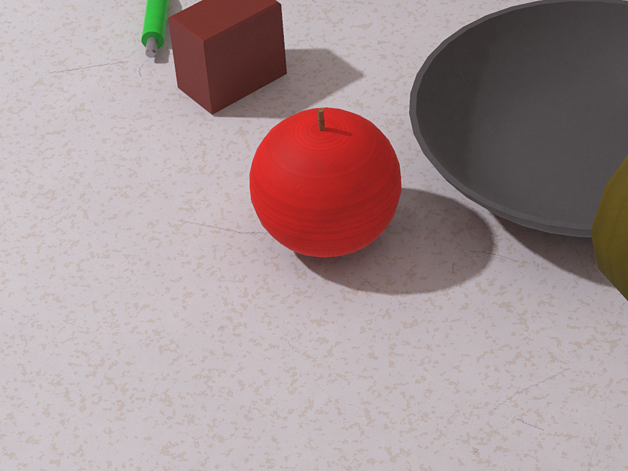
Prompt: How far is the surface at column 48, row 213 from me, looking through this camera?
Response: About 74.8 centimetres.

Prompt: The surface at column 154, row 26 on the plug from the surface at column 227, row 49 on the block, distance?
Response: About 6.7 centimetres.

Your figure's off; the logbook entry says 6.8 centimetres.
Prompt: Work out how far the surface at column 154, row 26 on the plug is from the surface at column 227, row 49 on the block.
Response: 6.8 centimetres.

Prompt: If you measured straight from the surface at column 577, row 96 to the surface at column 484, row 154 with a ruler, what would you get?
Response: About 6.1 centimetres.

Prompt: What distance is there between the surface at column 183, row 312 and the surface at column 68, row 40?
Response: About 20.3 centimetres.

